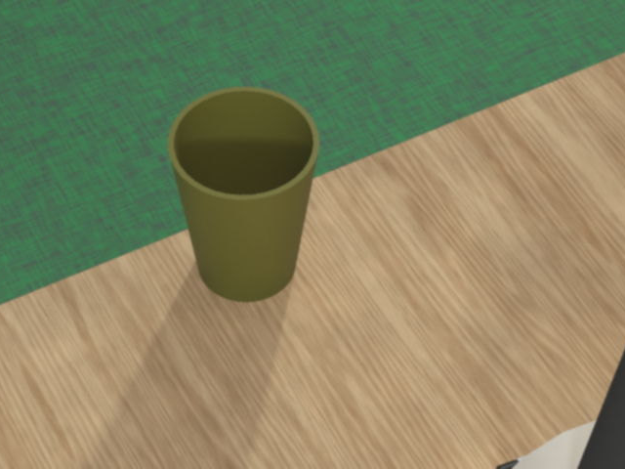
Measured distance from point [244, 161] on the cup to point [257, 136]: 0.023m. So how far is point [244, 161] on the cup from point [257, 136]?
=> 0.023m
